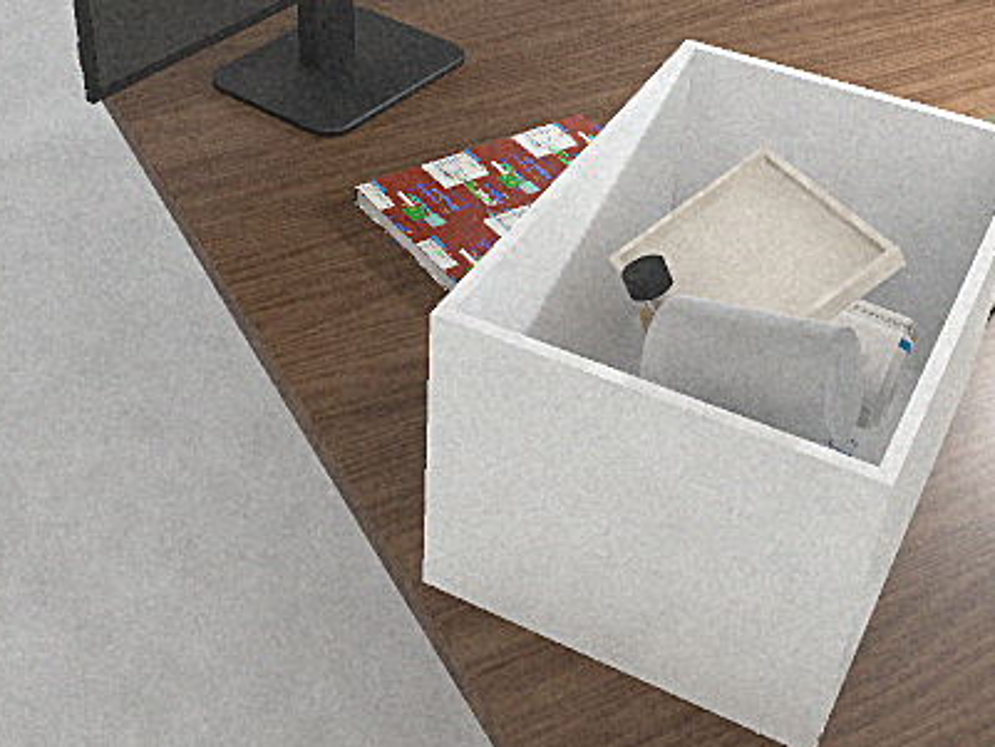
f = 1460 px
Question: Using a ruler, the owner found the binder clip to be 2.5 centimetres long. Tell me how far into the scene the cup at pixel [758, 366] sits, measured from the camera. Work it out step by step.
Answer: Physical span ~ 11.9 cm
Edge pixels: (643, 347), (862, 390)
Apparent span = sqrt((862 - 643)**2 + (390 - 347)**2) = 223 px
Distance from the camera = focal length * physical span / apparent span = 1460 * 11.9 / 223 = 77.9 cm
